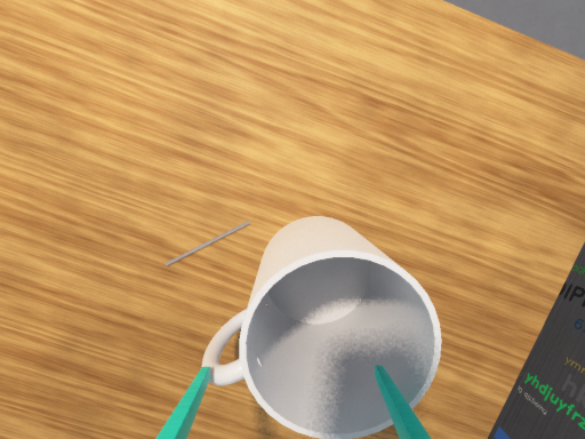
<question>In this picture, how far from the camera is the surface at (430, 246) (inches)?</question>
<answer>Roughly 10 inches.</answer>
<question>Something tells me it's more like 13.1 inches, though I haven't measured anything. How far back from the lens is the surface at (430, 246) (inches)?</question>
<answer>Roughly 10 inches.</answer>
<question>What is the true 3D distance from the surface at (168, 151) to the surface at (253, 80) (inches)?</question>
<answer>Roughly 3.3 inches.</answer>
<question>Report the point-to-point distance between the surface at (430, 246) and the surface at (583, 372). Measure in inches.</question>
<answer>Roughly 15 inches.</answer>
